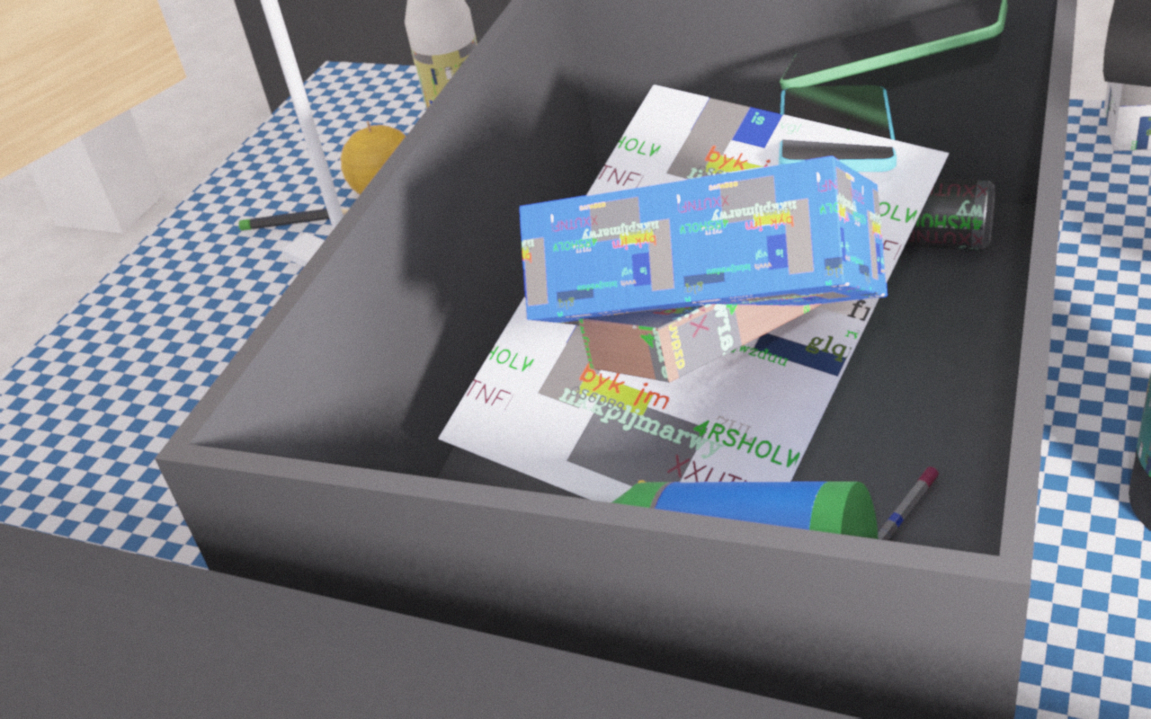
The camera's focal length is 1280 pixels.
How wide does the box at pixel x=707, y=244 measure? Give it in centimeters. Approx. 6.4 cm
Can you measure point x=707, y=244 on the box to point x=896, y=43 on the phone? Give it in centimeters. Approx. 36.4 cm
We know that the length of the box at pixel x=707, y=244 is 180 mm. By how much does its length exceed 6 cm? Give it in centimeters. 12 cm
